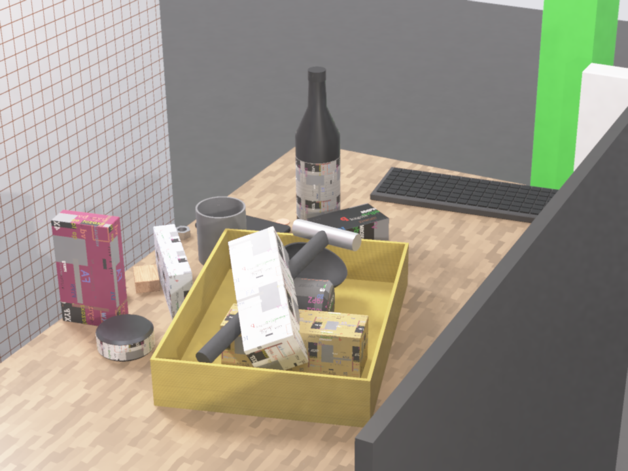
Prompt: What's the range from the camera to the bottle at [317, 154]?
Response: 2.07 m.

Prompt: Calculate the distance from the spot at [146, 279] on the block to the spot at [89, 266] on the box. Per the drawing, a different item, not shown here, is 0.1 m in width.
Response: 0.15 m.

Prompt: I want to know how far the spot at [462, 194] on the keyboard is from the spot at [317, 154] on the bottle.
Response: 0.34 m.

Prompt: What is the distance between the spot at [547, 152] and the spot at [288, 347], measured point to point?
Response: 2.39 m.

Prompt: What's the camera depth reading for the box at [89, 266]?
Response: 1.87 m.

